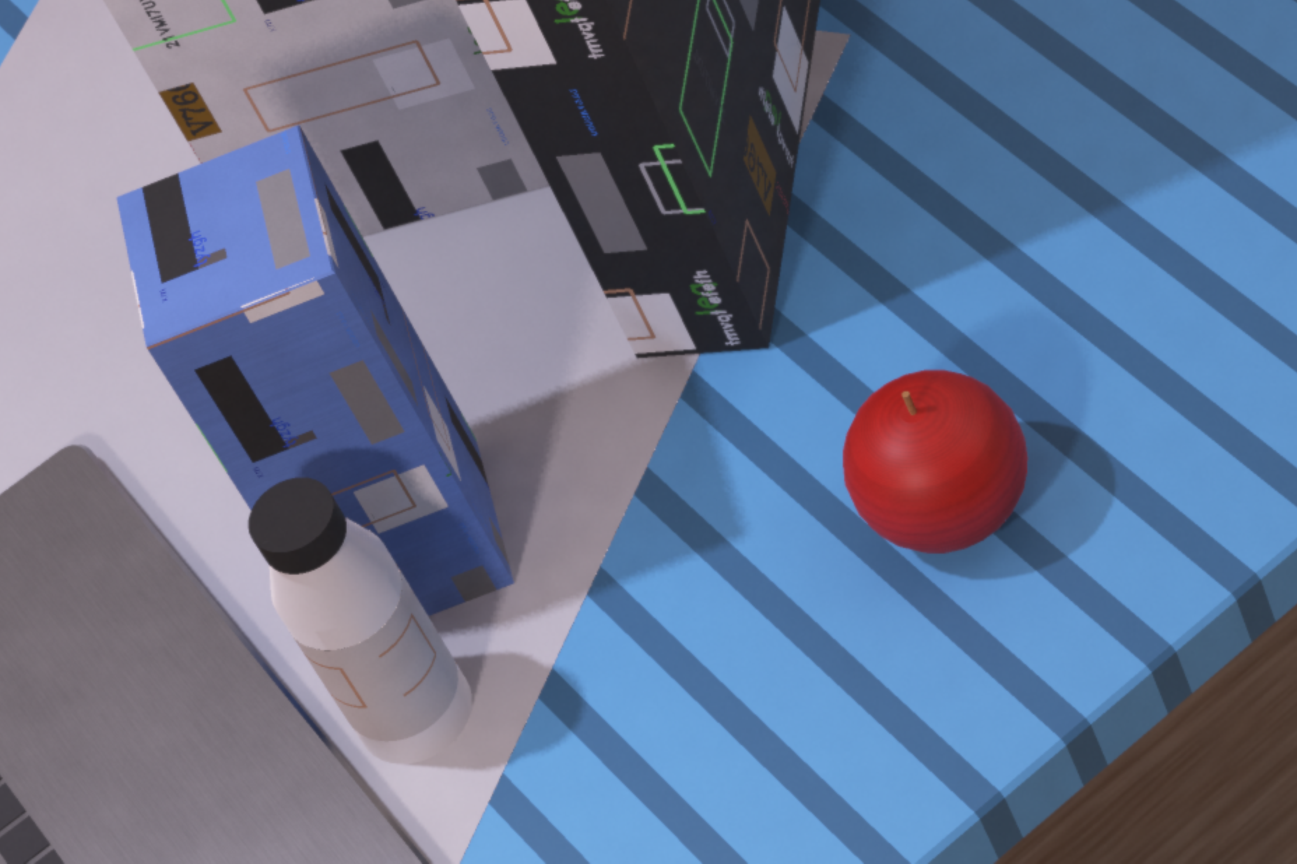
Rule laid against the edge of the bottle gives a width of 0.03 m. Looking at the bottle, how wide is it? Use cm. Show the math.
Physical size = 3.0 cm (given)
No estimate is needed, so the answer is 3.0 cm.
